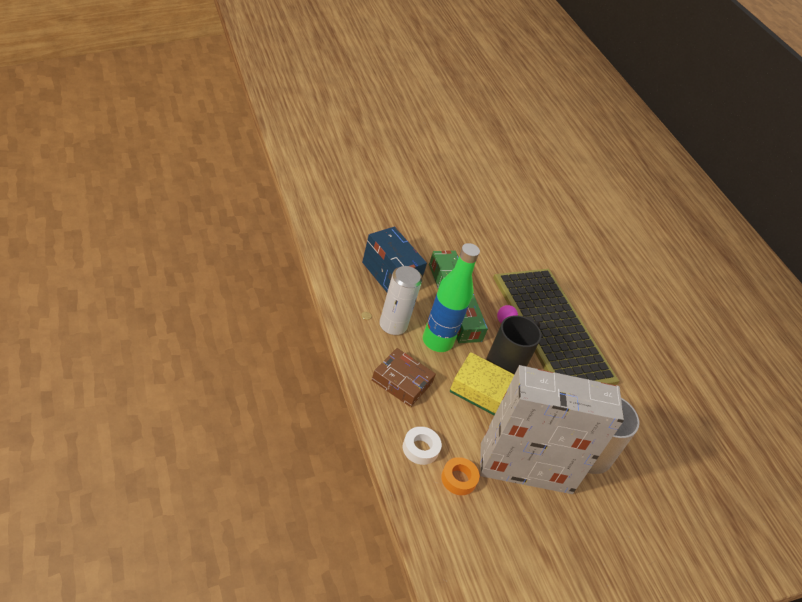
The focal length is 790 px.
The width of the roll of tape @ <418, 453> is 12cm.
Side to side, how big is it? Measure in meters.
0.12 m.

